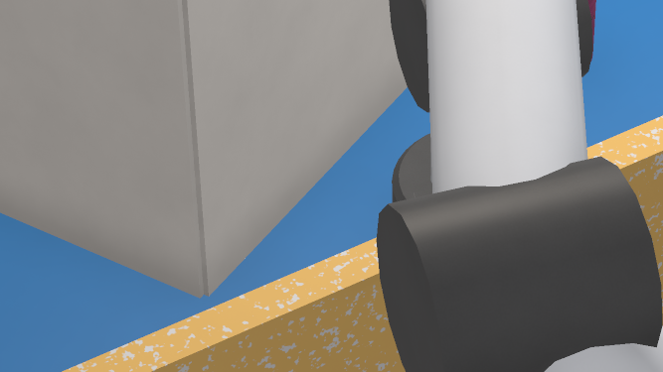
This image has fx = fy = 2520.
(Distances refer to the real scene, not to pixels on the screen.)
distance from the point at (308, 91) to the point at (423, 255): 530 millimetres
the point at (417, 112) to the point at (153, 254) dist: 220 millimetres
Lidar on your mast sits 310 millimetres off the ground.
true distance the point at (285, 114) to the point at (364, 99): 100 millimetres
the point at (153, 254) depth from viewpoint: 1474 millimetres
